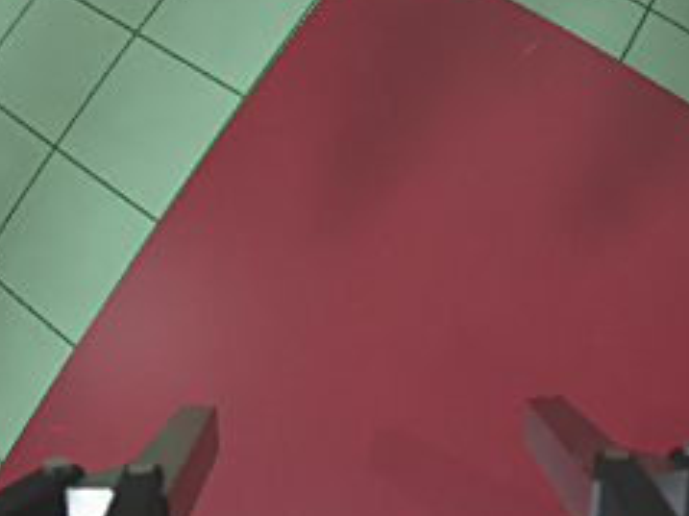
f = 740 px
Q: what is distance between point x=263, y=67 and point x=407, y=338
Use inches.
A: 4
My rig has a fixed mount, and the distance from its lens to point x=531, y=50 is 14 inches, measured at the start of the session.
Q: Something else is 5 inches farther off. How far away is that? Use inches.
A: 19
